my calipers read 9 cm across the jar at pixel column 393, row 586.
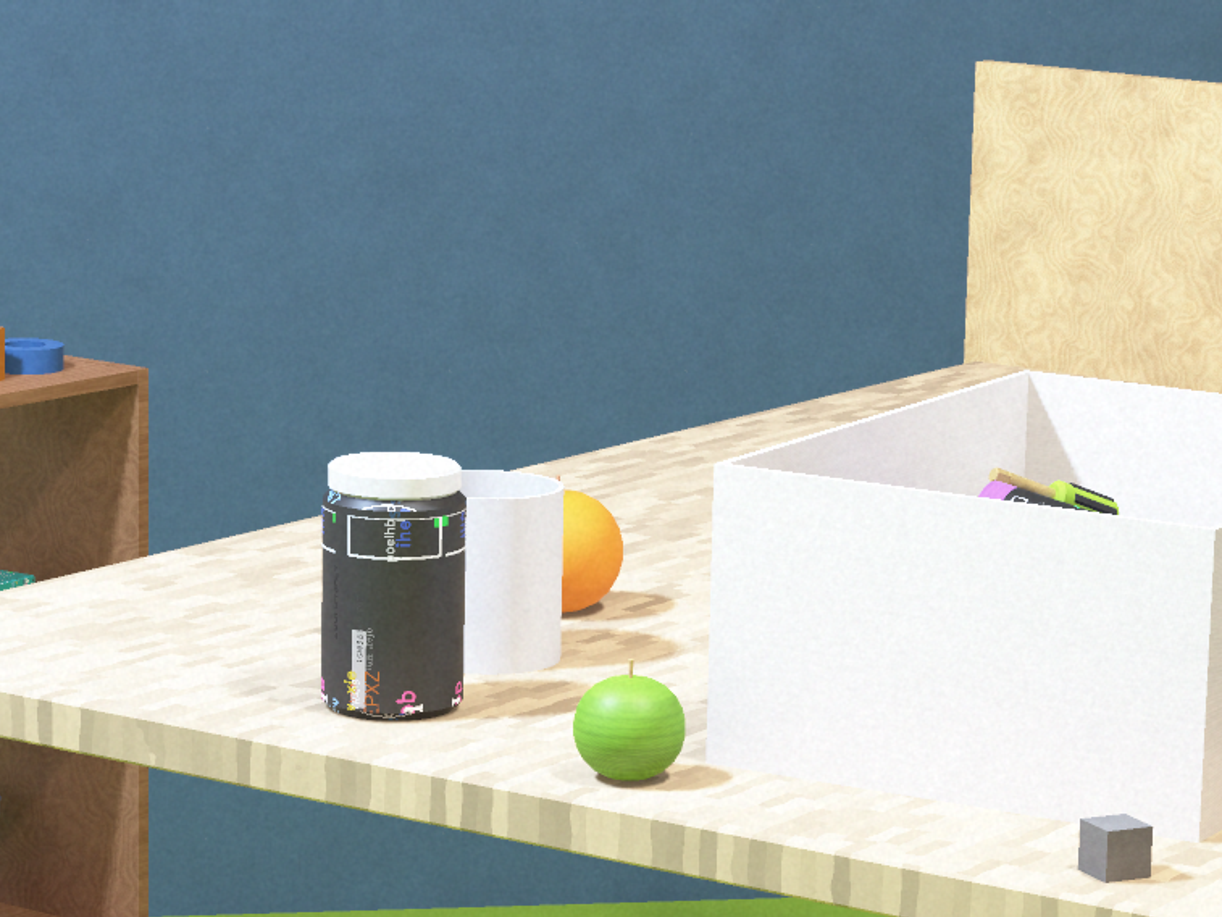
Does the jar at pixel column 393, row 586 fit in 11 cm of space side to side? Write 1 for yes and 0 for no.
1
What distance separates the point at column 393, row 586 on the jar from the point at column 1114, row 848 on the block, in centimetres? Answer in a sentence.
The 3D distance between the point at column 393, row 586 on the jar and the point at column 1114, row 848 on the block comes to 55 cm.
